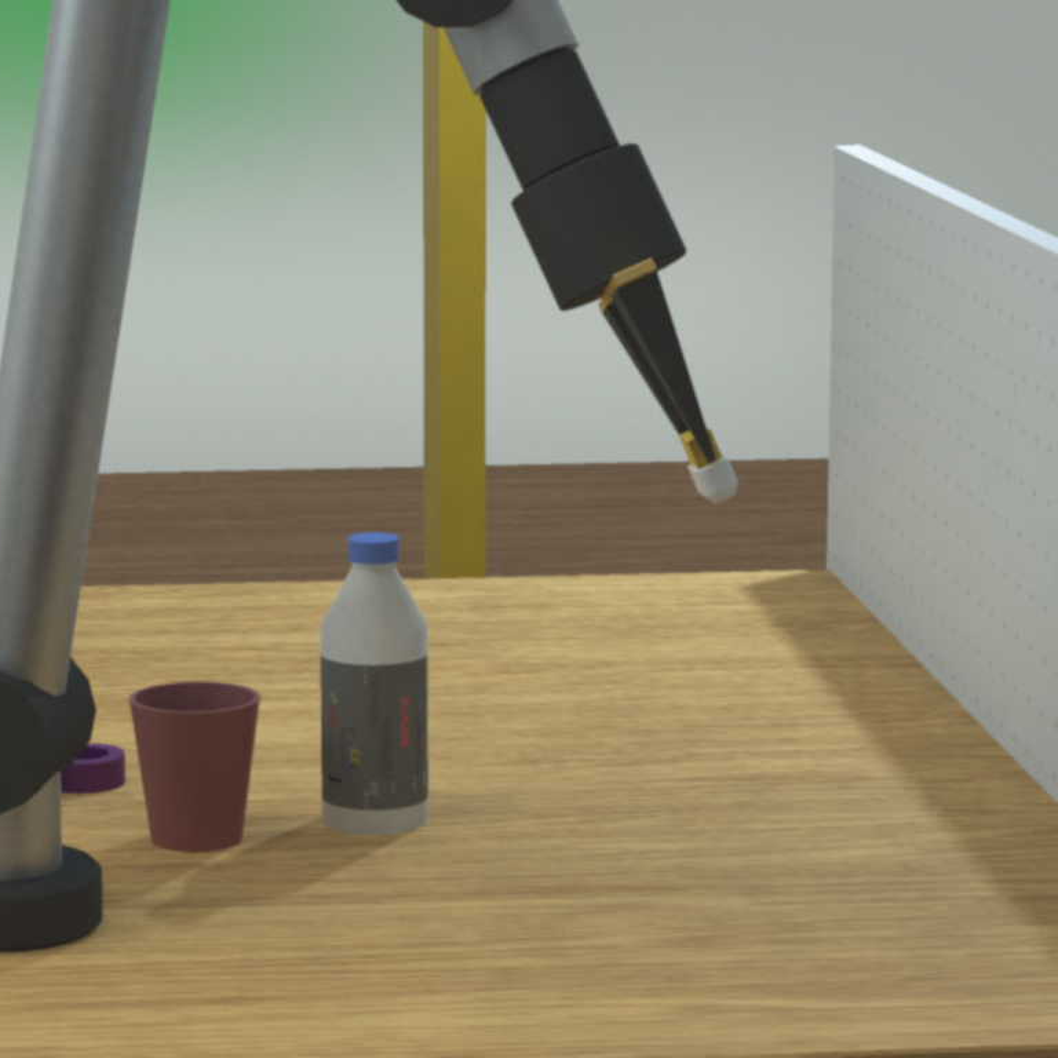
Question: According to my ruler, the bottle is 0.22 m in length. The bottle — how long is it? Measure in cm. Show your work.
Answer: Real size: about 22.0 cm, as given
No estimate is needed, so the answer is 22.0 cm.
